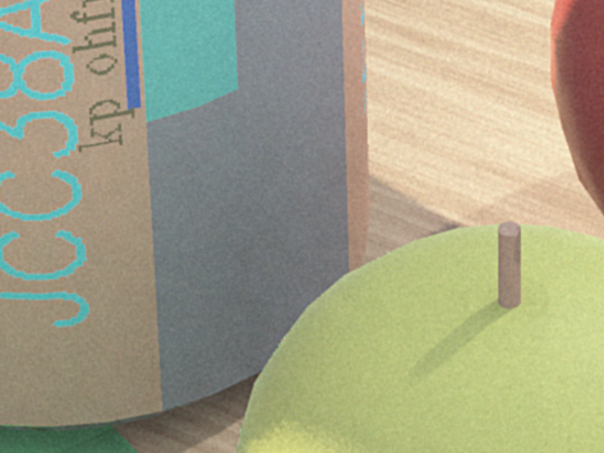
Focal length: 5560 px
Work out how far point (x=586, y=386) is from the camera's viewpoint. 23.4 in, roughly.
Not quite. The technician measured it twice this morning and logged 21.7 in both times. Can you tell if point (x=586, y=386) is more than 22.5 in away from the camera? no
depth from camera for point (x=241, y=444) Depth: 22.4 in.
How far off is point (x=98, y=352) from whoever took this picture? That's 24.1 in.
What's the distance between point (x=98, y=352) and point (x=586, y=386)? 3.1 in
